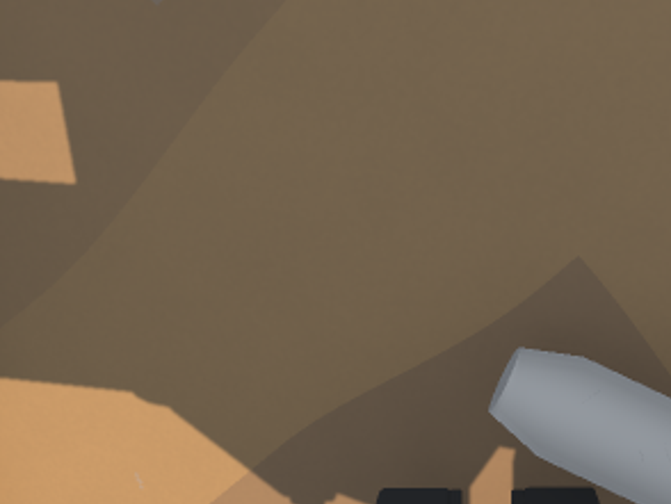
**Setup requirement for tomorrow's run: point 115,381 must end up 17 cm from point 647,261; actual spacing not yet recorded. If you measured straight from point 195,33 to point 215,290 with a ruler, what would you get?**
Straight-line distance, point 195,33 to point 215,290: 3.1 cm.

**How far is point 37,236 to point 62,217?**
Point 37,236 and point 62,217 are 0.5 cm apart.

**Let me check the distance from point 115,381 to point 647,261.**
A string stretched from point 115,381 to point 647,261 would measure 7 cm.

